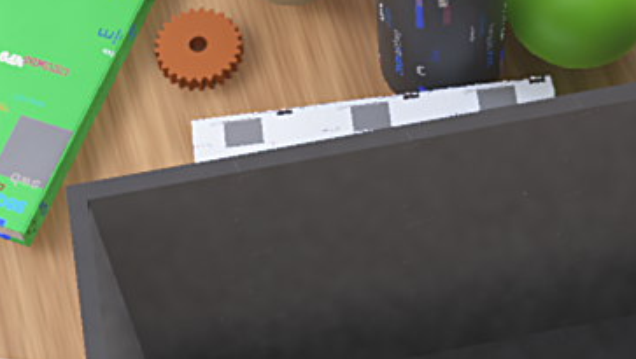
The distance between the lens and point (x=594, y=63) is 0.988 meters.
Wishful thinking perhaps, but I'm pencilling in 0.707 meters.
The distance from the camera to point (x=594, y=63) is 0.988 meters.
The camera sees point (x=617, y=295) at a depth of 0.923 meters.
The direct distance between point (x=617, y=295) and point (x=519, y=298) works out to 0.052 meters.
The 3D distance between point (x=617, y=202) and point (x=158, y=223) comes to 0.202 meters.
